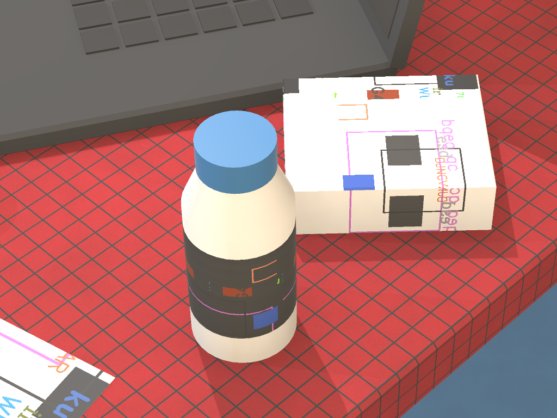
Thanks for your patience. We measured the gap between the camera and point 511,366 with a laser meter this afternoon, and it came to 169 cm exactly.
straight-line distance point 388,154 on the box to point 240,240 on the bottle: 12 cm
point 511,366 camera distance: 169 cm
